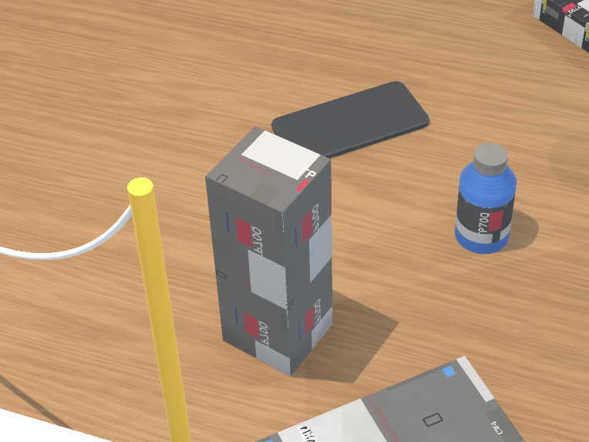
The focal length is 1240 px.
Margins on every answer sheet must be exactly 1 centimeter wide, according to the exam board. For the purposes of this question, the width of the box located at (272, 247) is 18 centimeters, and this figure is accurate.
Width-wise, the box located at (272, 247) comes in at 18 centimeters.
